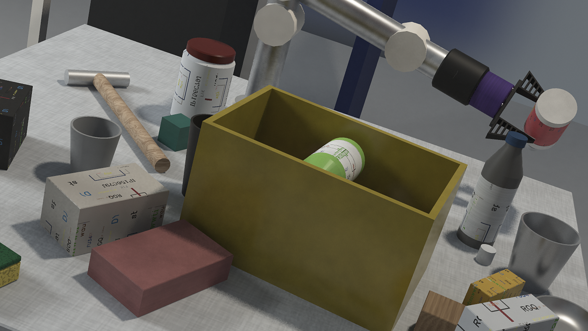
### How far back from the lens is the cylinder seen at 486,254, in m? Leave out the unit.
1.184

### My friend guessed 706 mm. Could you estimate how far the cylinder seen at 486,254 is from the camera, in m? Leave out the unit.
1.184

